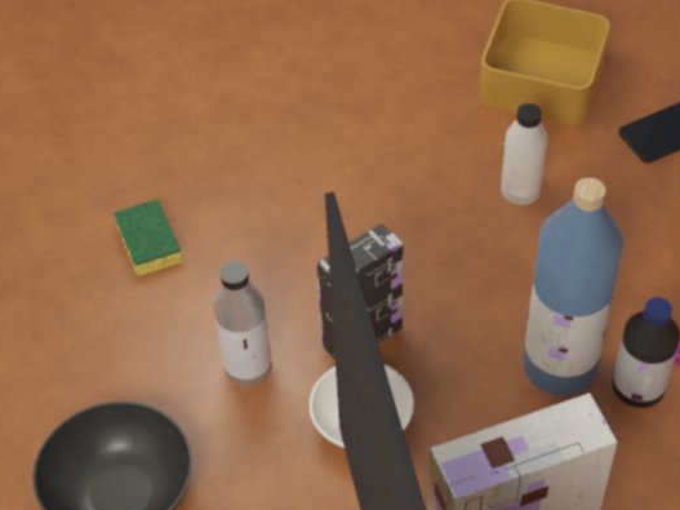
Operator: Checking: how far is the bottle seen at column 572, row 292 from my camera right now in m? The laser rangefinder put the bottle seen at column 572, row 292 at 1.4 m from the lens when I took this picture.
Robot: 1.4
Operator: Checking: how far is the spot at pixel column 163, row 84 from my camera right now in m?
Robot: 1.88
